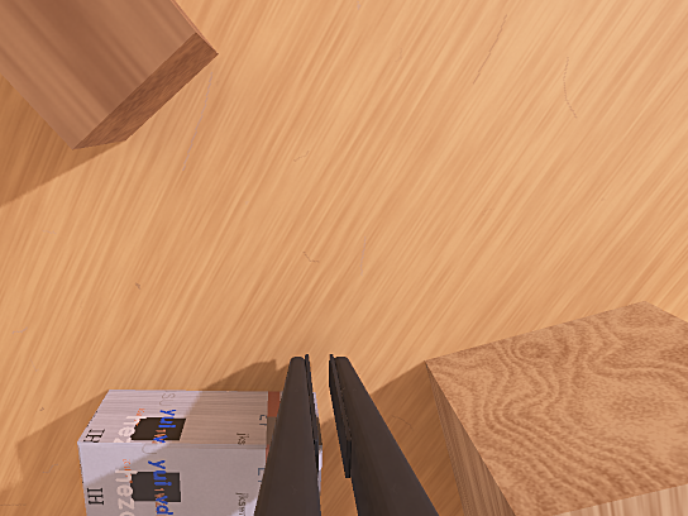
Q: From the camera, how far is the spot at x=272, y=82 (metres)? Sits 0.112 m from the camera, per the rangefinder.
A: 0.112 m
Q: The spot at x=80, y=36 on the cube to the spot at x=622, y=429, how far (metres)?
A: roughly 0.128 m
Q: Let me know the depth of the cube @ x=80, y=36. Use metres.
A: roughly 0.075 m
